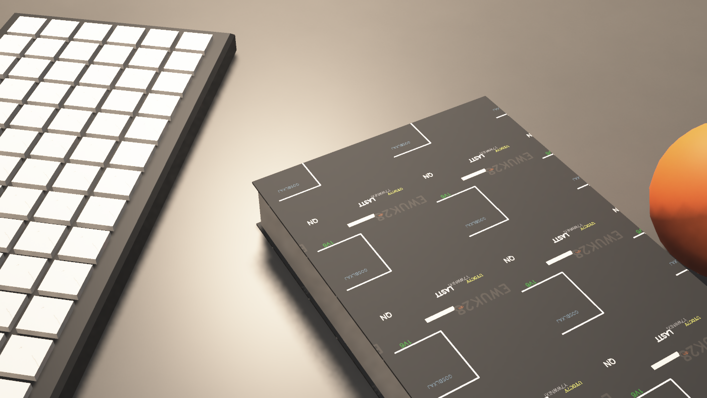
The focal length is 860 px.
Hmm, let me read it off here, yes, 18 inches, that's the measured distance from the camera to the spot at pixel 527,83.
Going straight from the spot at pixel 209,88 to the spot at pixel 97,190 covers 3.6 inches.
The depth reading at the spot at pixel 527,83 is 18 inches.
